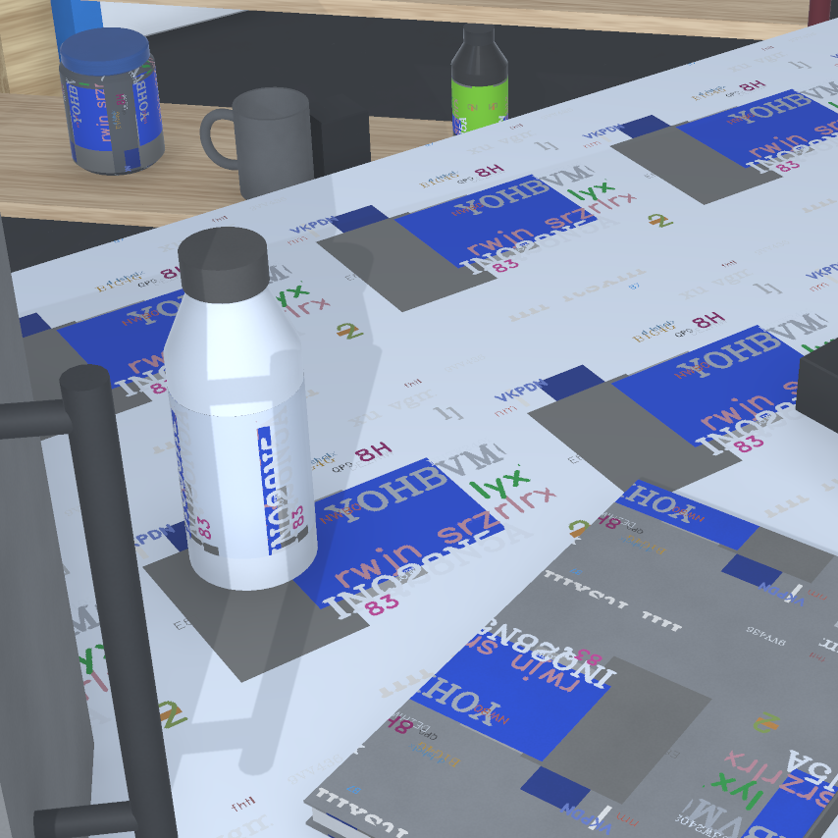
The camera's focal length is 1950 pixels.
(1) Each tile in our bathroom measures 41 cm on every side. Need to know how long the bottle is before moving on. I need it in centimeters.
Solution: It comes to about 13.6 cm.
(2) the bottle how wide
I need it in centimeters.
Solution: 4.7 cm
